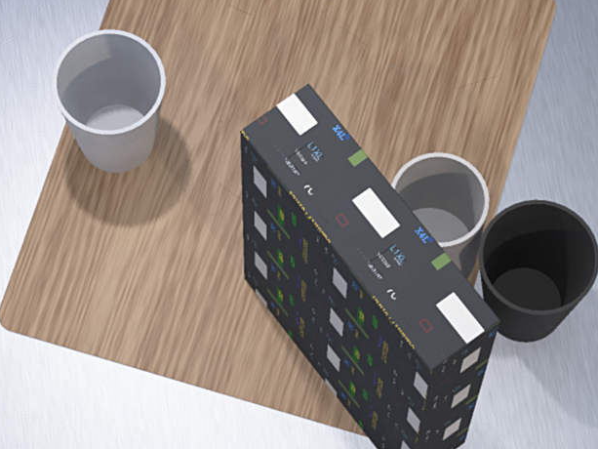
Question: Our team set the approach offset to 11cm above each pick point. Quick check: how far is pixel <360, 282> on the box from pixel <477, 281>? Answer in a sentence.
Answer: The direct distance between pixel <360, 282> on the box and pixel <477, 281> works out to 33cm.

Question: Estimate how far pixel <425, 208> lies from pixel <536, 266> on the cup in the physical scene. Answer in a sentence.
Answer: In the real scene, pixel <536, 266> on the cup and pixel <425, 208> are separated by 9cm, point to point.

